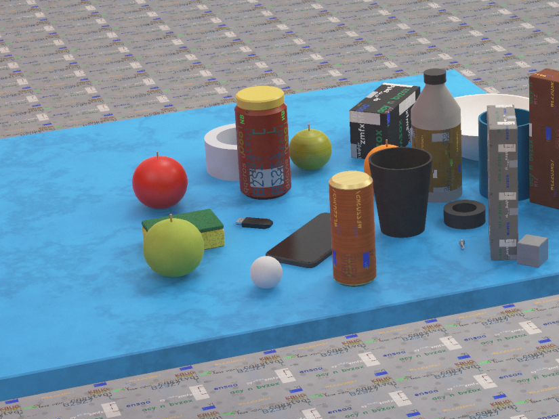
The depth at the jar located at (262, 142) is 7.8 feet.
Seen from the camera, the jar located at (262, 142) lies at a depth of 7.8 feet.
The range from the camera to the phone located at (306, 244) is 7.4 feet.
